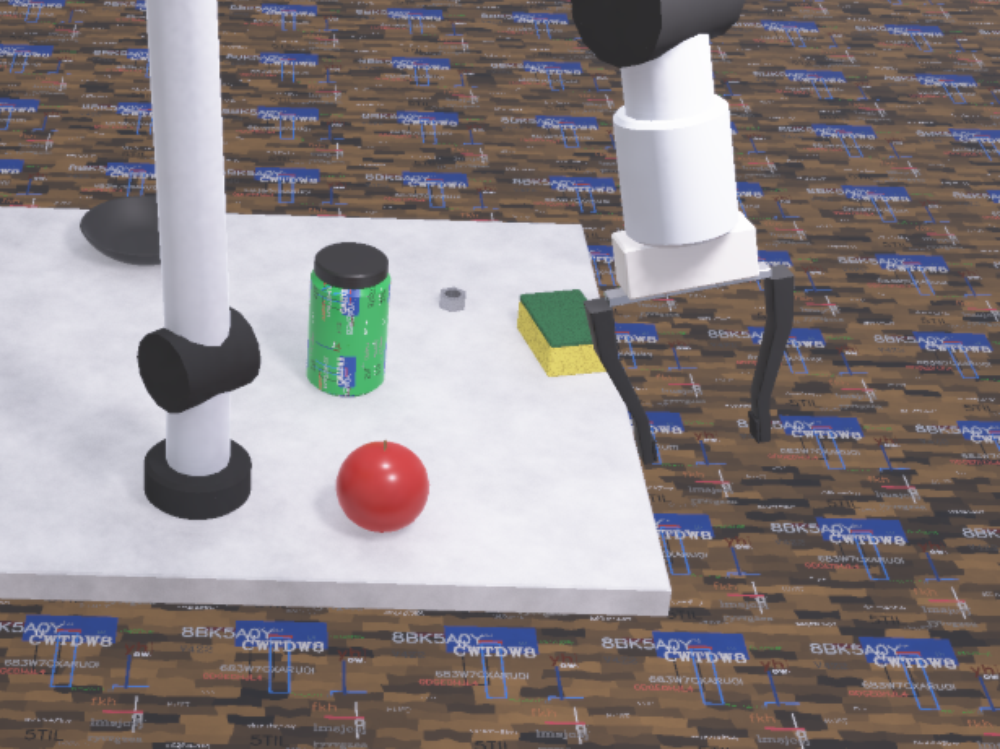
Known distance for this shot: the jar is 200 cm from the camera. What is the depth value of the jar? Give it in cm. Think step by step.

Distance from the camera: about 200.0 cm (as stated)
There's nothing to calculate: the depth is 200.0 cm.
